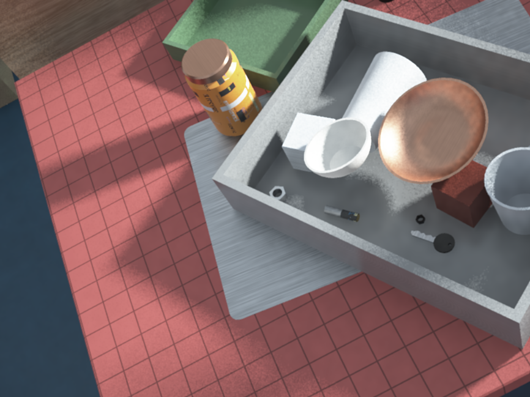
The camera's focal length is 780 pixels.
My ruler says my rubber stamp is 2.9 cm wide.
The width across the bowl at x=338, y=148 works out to 8.2 cm.
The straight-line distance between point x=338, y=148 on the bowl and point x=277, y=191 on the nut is 10.3 cm.
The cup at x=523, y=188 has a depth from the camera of 88.8 cm.
